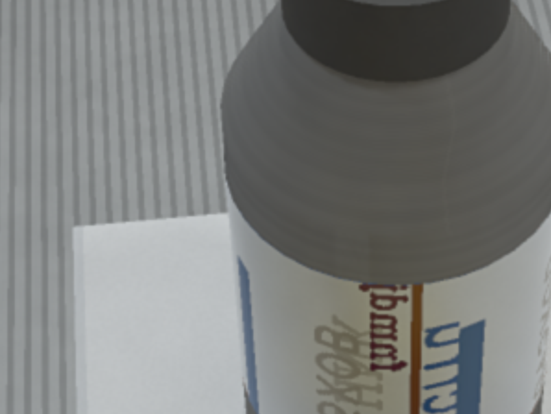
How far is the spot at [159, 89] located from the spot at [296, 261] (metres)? Looks like 1.149 m.
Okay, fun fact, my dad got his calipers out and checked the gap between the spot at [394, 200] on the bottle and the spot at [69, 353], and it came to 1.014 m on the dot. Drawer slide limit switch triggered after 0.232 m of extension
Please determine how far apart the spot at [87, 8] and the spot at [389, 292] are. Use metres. Straight line: 1.223 m.
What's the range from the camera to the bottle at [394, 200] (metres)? 0.254 m.
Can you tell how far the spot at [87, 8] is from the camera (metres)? It's 1.467 m away.
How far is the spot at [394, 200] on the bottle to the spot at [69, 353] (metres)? I get 1.014 m.
